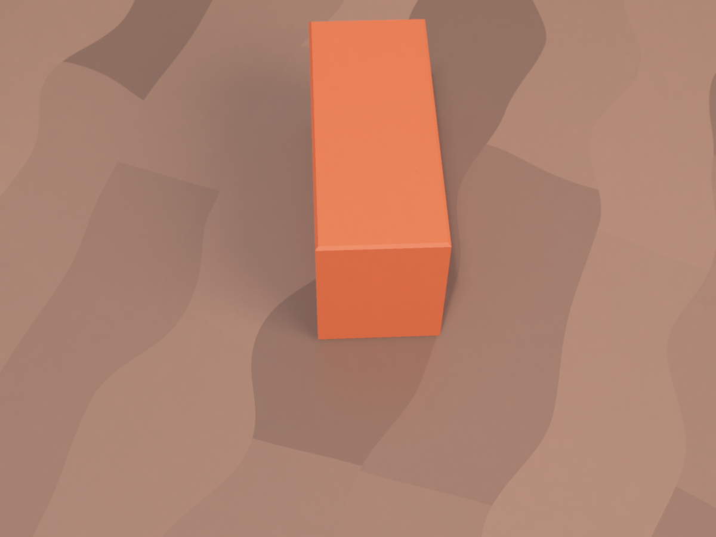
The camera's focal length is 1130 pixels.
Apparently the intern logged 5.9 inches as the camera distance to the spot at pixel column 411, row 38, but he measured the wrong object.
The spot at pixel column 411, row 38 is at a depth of 12.6 inches.
